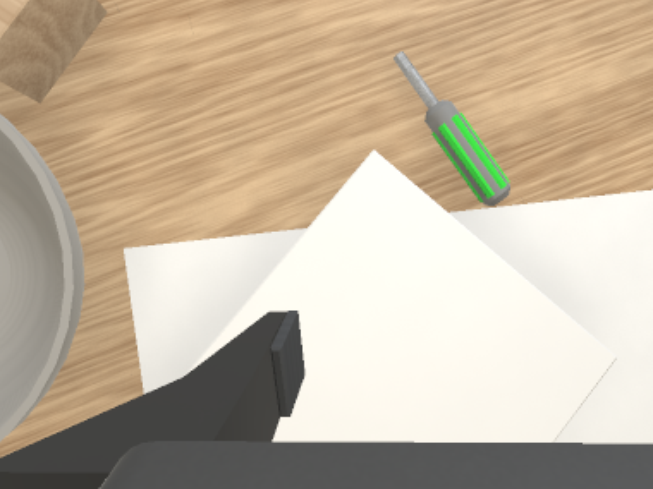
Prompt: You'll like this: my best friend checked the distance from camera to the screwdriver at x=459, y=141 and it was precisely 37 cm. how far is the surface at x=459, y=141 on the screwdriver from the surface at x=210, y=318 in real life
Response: Approx. 19 cm

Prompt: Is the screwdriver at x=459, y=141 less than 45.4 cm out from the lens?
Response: Yes

